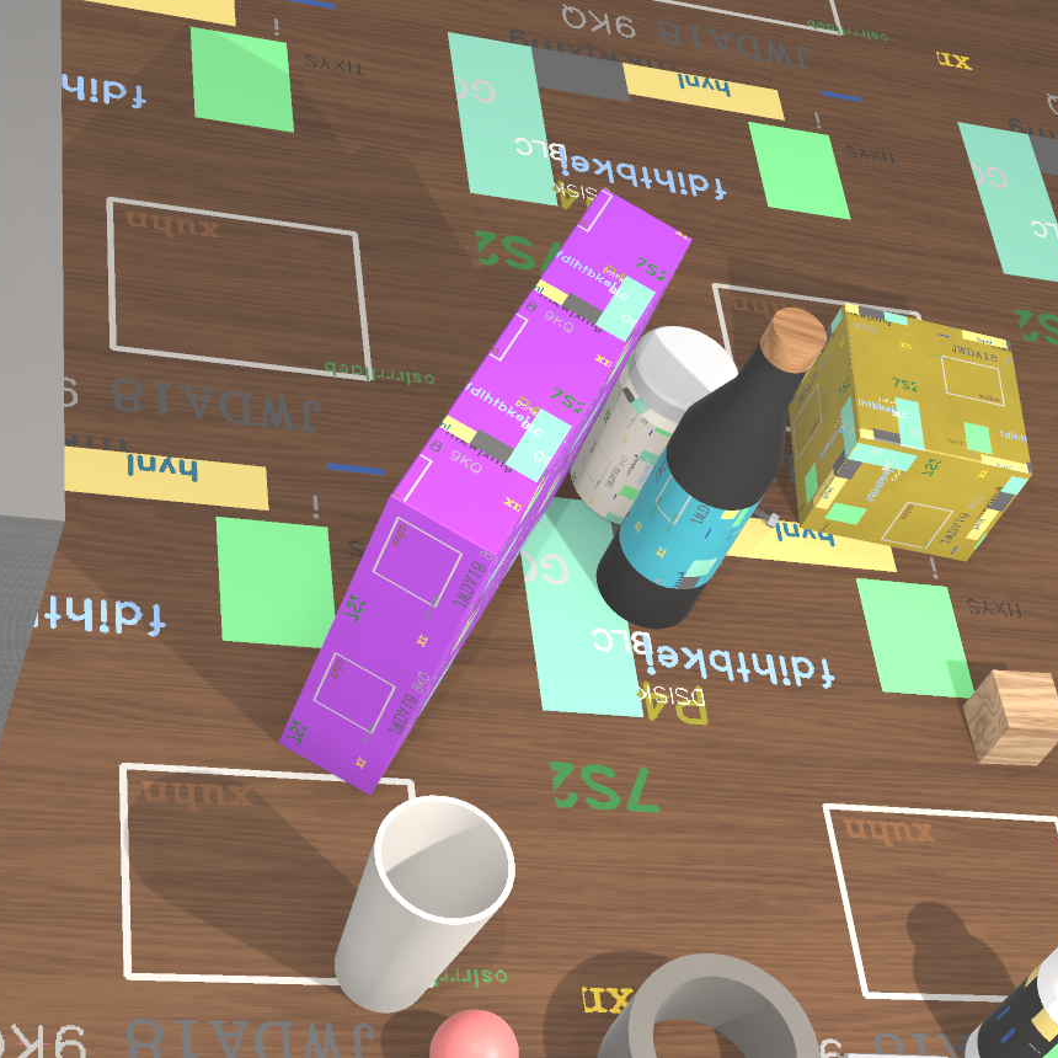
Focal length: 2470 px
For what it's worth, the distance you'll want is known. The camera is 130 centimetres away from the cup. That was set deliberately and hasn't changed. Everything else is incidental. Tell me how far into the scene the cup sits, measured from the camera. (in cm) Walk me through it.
Depth = 130.0 cm (from the question)
No estimate is needed, so the answer is 130.0 cm.
